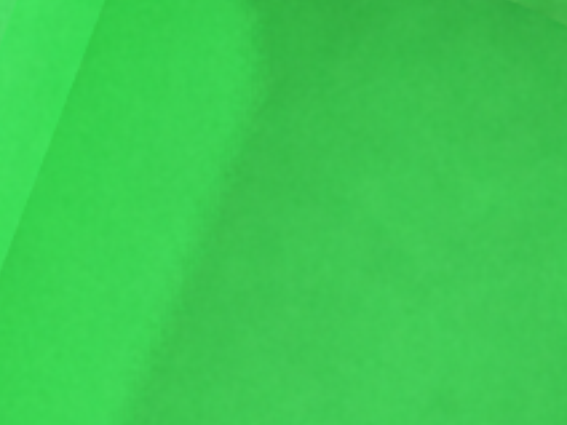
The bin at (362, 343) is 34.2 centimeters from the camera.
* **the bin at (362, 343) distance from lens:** 34.2 centimeters
